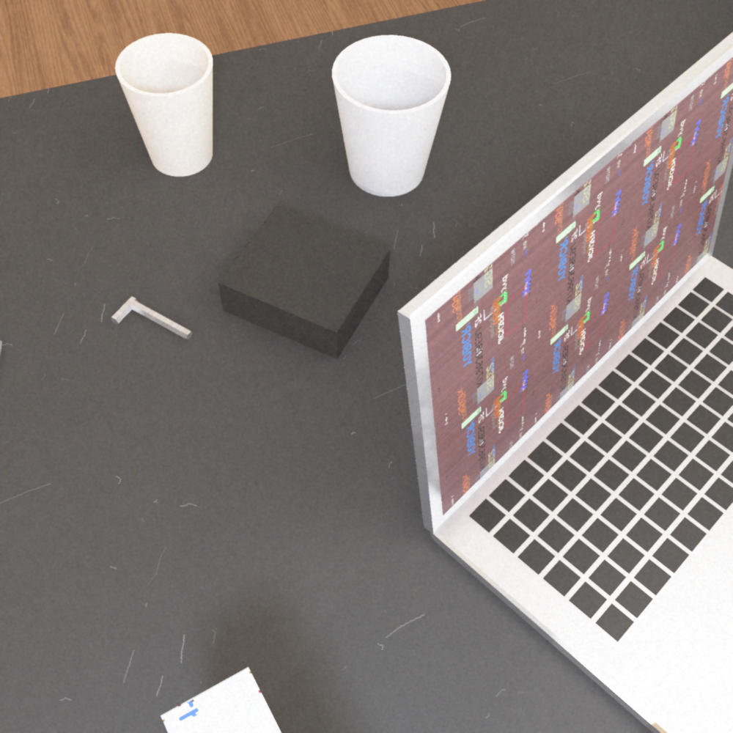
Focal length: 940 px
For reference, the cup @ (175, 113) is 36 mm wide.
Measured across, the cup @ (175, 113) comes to 36 mm.
